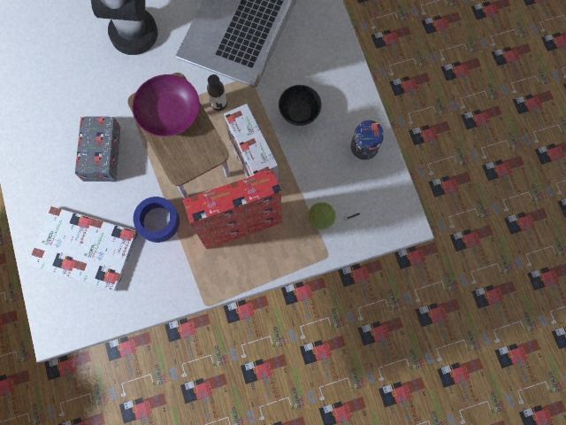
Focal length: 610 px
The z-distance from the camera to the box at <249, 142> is 4.6 ft.
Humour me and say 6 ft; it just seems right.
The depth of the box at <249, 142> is 4.6 ft.
